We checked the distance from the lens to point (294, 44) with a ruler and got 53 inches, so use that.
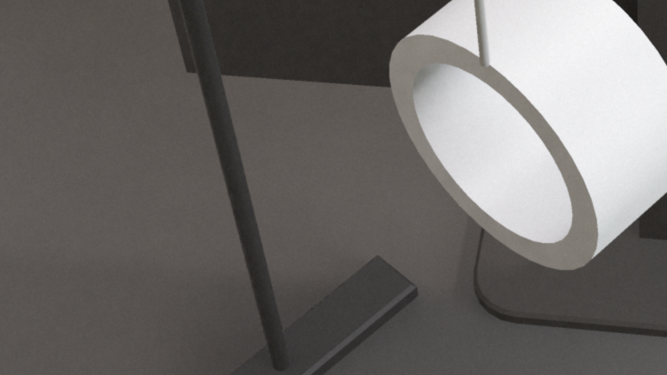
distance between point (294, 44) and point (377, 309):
7 inches
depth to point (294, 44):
53 inches
